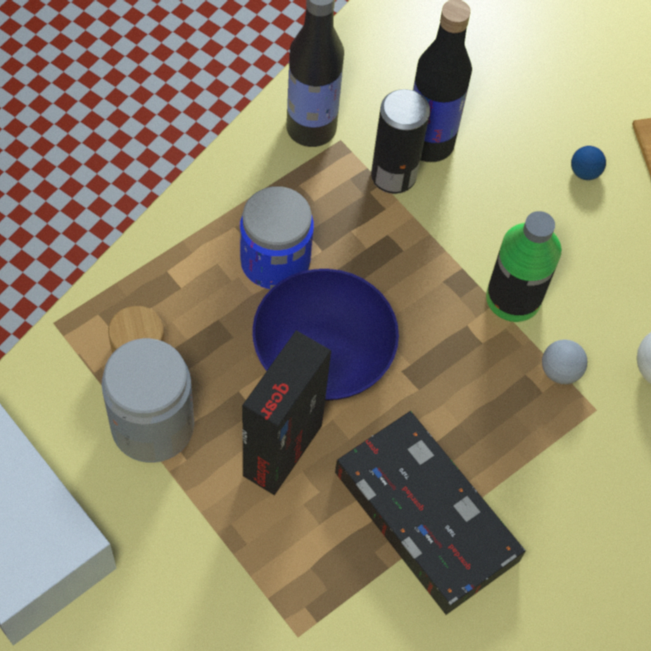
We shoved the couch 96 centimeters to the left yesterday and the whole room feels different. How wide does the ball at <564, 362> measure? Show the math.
Distance from the camera ≈ 144.6 cm
Edge pixels: (542, 361), (586, 361)
Span in pixels = 586 - 542 = 44 px
Focal length ≈ 1390 px
Physical span = distance from the camera × span in pixels / focal length = 144.6 × 44 / 1390 = 4.6 cm
